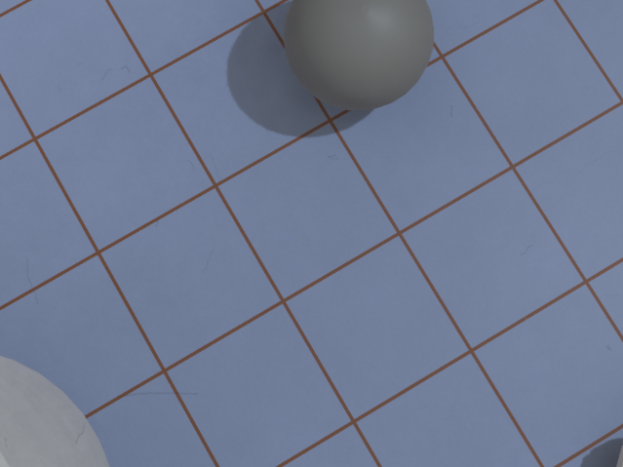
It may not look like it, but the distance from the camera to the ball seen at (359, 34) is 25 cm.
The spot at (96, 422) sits 27.1 cm from the camera.
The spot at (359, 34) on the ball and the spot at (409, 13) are 1.4 cm apart.
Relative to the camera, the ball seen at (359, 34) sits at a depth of 25 cm.
